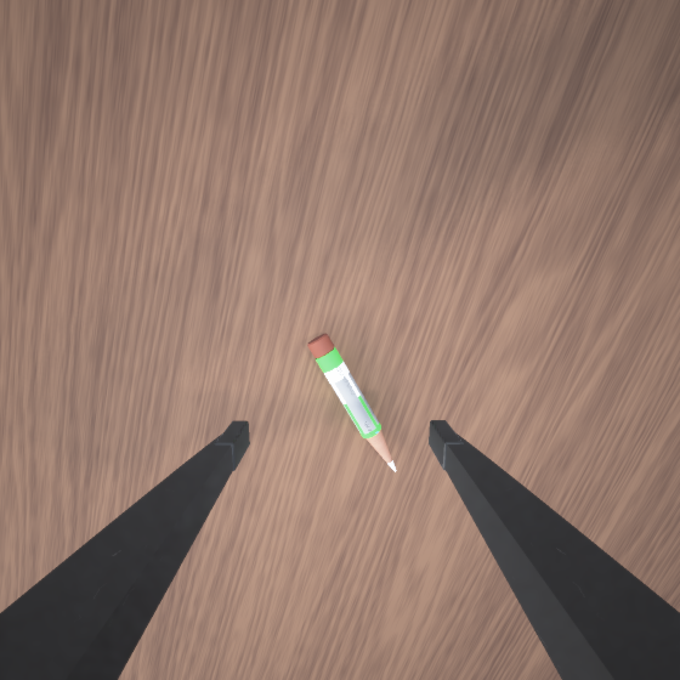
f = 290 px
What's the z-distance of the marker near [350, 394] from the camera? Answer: 19.7 centimetres
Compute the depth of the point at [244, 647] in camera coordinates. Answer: 26.7 centimetres
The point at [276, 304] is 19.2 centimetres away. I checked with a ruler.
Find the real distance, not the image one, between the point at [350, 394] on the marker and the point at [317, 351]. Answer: 3.6 centimetres
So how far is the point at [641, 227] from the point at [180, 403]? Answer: 32.9 centimetres
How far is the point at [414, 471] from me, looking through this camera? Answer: 21.7 centimetres
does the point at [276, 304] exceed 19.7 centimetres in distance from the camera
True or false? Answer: false
